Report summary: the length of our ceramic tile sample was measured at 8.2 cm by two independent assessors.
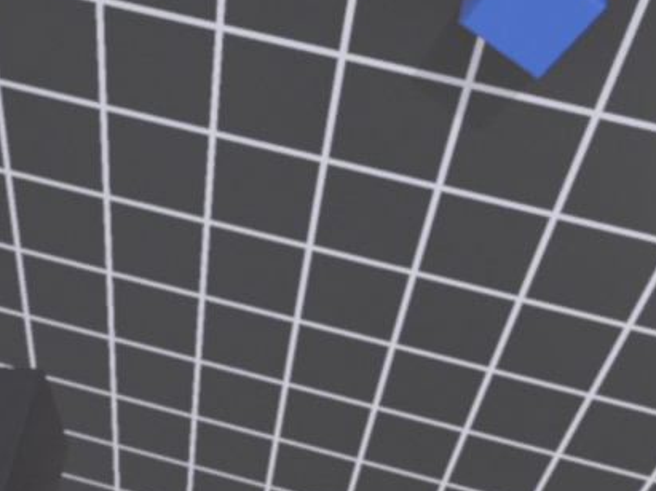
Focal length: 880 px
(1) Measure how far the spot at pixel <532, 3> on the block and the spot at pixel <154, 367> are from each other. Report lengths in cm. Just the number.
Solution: 24.2
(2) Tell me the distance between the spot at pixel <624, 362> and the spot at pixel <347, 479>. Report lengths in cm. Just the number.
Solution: 15.2
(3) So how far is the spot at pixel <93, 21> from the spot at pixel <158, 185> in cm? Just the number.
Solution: 6.7
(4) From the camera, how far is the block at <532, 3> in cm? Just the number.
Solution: 24.5
